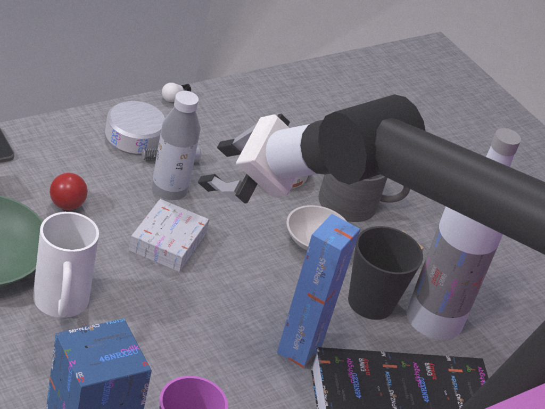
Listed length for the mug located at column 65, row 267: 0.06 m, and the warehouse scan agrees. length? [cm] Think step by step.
Real size = 6.0 cm, as given
So the length is 6.0 cm.
